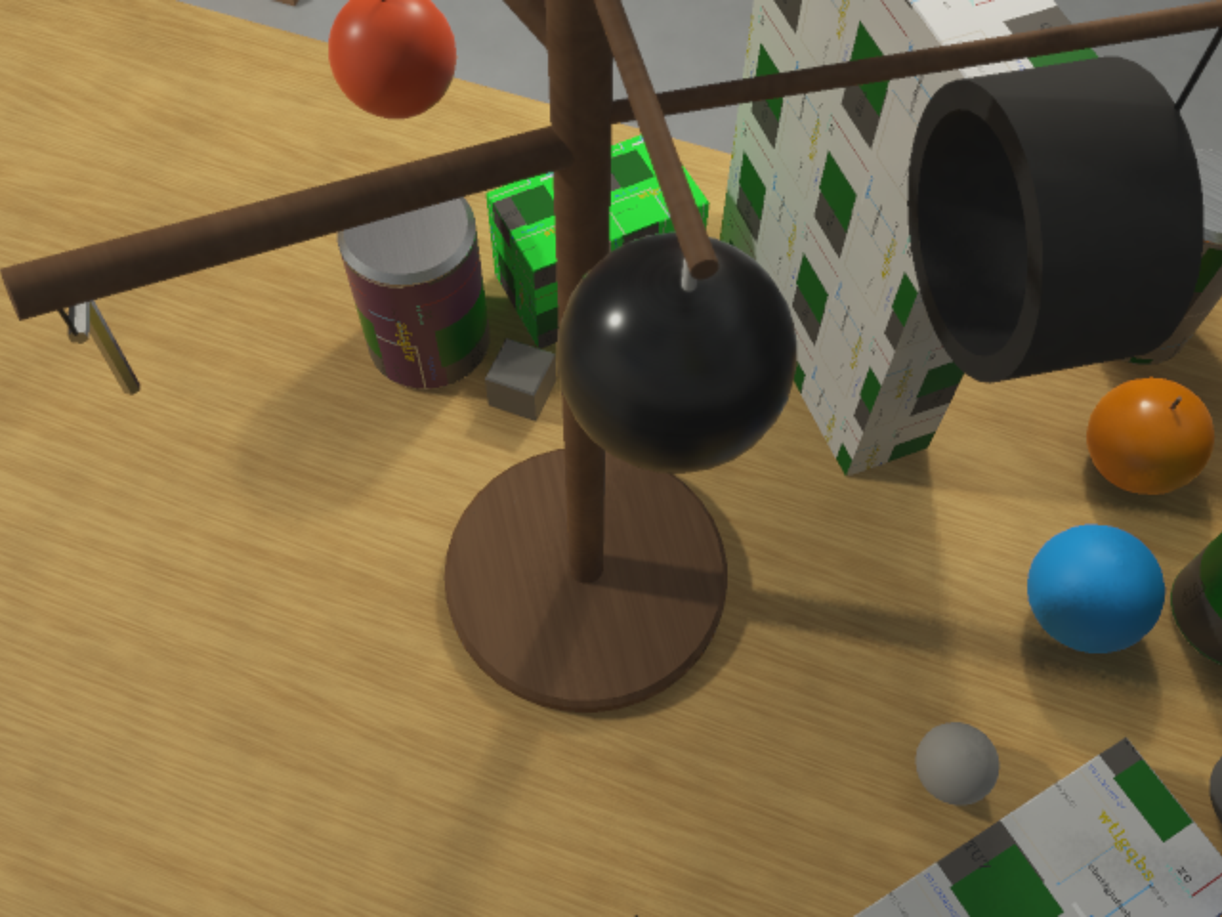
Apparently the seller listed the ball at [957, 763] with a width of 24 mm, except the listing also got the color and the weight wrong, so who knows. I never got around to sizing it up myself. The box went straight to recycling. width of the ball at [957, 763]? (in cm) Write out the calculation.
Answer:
Depth ≈ 58.4 cm
Edges: (917, 763), (997, 763)
Apparent size = 997 − 917 = 80 px
Focal length ≈ 1210 px
True size = depth × apparent size / focal length = 58.4 × 80 / 1210 = 3.9 cm
